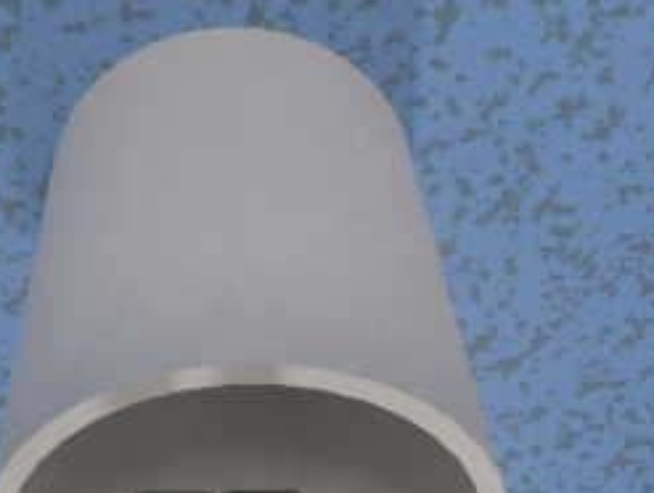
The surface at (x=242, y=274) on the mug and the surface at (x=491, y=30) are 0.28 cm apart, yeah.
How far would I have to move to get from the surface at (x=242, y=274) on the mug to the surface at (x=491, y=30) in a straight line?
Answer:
0.28 cm can't be right. It looks like about 7.7 cm.
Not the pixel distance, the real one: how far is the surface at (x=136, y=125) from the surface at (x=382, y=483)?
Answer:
Straight line: 6.8 cm.
